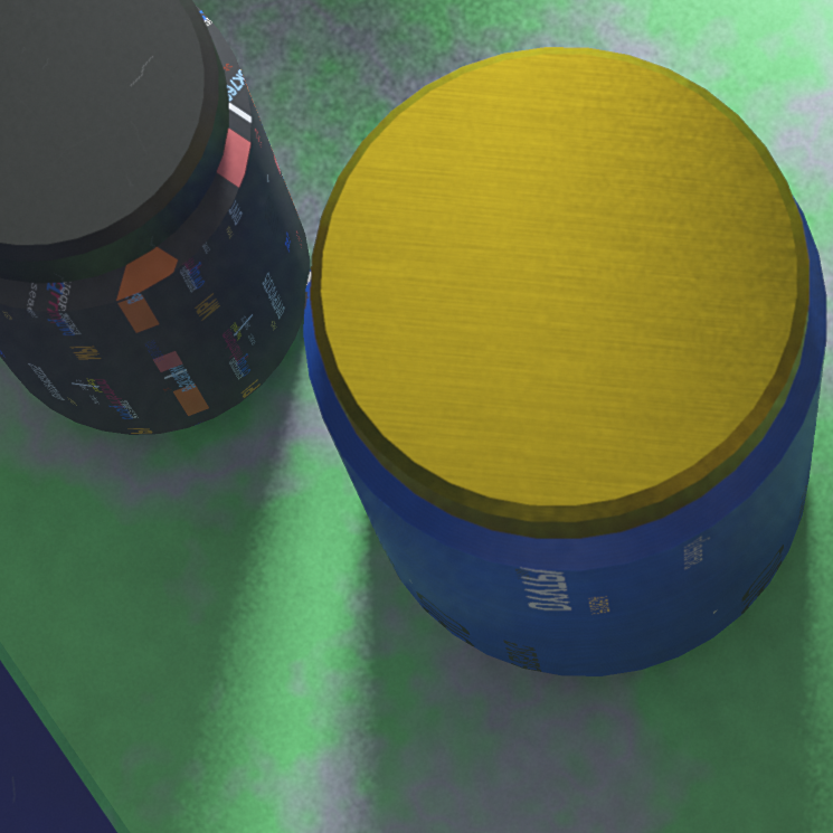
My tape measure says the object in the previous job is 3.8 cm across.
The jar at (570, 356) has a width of 8 cm.
